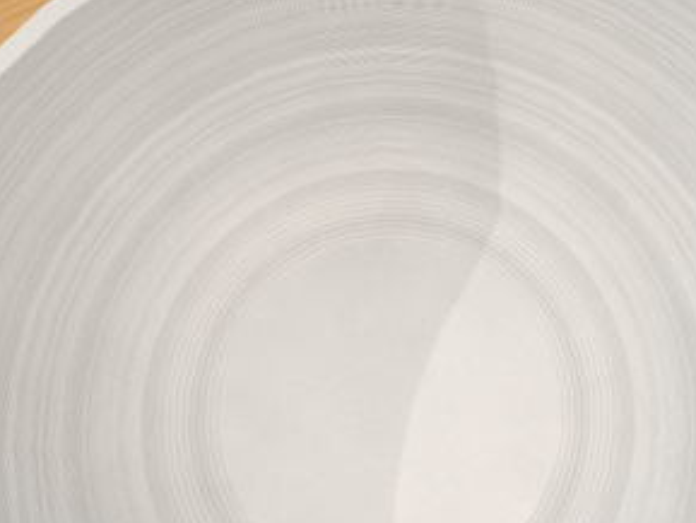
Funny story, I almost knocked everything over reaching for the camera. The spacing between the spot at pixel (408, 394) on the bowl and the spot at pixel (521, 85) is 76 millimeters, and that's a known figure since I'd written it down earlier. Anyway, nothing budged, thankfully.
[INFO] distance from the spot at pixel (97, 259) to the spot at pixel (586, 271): 112 millimeters
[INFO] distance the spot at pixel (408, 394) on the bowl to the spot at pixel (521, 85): 76 millimeters
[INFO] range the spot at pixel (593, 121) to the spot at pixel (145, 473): 125 millimeters
